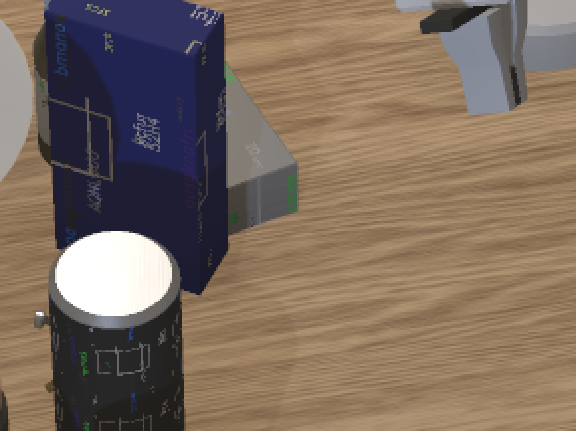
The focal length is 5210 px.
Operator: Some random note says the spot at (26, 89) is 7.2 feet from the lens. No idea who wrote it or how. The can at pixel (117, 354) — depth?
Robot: 8.5 feet
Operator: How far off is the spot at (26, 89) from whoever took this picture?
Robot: 9.2 feet
